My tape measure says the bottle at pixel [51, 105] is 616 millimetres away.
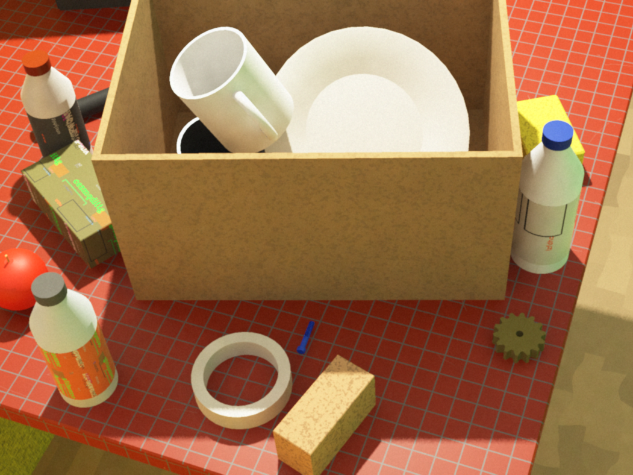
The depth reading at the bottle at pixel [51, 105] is 616 millimetres.
